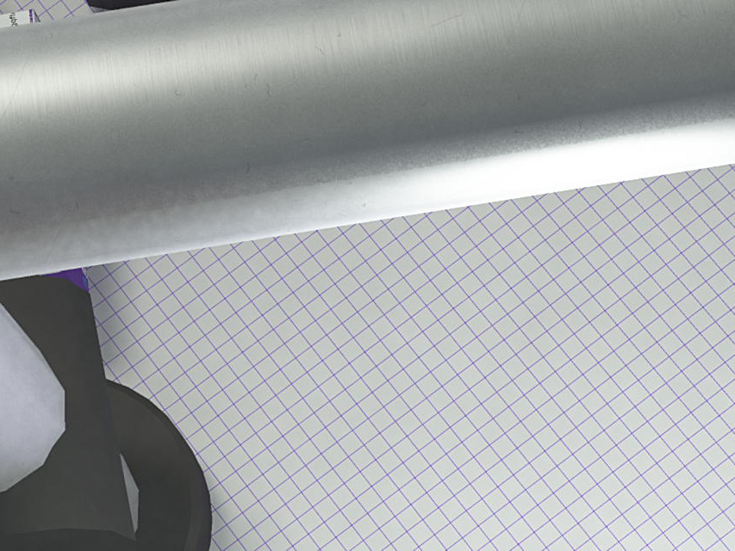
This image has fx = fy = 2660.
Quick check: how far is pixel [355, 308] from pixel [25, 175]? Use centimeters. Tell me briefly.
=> Pixel [355, 308] and pixel [25, 175] are 47.5 cm apart.
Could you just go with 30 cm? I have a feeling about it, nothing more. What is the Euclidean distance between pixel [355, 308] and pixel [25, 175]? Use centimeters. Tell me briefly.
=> The straight-line distance between pixel [355, 308] and pixel [25, 175] is 47.5 cm.
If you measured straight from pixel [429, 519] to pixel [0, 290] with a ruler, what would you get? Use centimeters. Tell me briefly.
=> A straight line from pixel [429, 519] to pixel [0, 290] would be 25.4 cm long.
